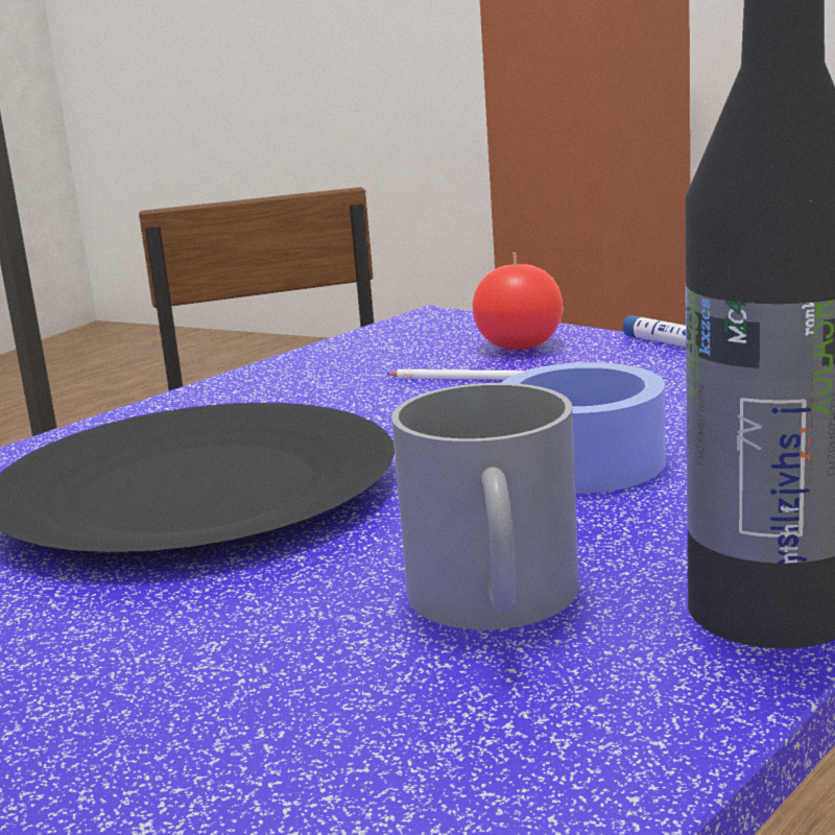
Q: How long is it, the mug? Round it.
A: 12 centimeters.
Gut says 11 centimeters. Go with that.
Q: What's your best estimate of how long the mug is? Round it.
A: 12 centimeters.
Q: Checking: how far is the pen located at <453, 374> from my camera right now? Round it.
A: 92 centimeters.
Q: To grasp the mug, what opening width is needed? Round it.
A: 8 centimeters.
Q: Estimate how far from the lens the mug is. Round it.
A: 54 centimeters.
